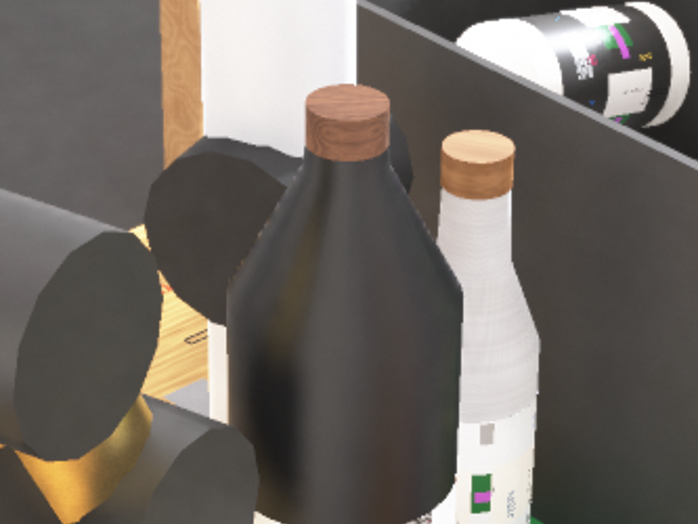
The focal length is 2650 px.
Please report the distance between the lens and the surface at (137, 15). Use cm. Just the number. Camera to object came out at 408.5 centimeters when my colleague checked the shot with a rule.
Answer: 408.5
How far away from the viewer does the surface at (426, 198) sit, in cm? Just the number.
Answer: 124.9
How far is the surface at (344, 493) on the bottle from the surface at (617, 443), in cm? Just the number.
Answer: 25.5
